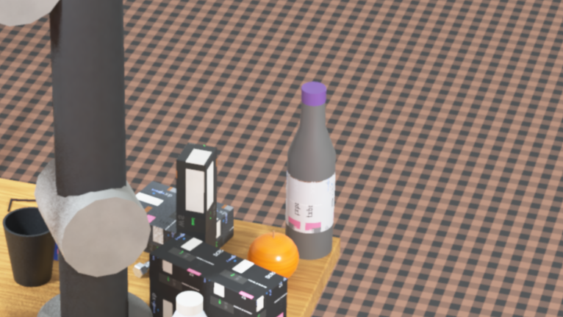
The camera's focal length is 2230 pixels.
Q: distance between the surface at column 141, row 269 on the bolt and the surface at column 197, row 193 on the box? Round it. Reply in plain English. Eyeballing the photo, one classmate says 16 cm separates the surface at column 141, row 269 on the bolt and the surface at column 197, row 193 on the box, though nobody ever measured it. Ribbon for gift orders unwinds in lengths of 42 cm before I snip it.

The surface at column 141, row 269 on the bolt and the surface at column 197, row 193 on the box are 15 cm apart.

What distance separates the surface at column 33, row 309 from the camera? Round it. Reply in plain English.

The surface at column 33, row 309 sits 270 cm from the camera.

